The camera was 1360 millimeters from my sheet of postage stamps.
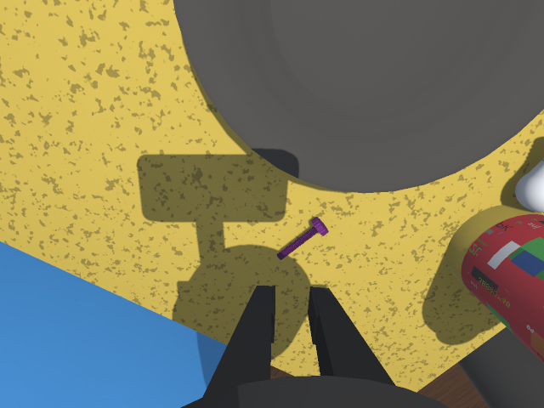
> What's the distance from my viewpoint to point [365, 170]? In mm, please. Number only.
134
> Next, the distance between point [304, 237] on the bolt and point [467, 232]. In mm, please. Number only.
100
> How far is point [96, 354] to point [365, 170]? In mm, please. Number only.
474
